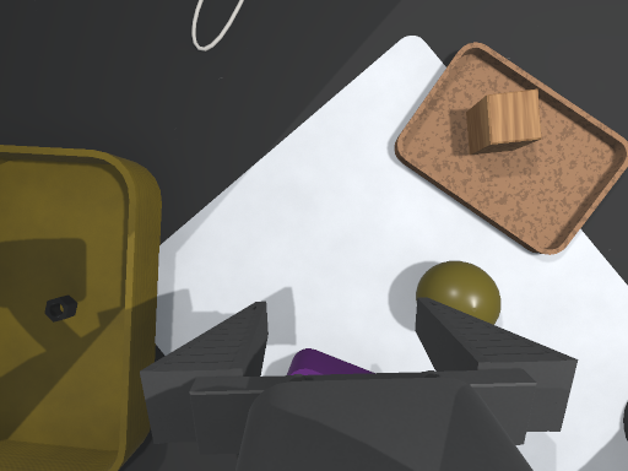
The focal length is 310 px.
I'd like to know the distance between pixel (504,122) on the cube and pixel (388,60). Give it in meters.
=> 0.104
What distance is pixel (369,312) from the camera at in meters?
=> 0.258
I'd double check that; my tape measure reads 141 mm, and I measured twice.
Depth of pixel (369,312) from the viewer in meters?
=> 0.141
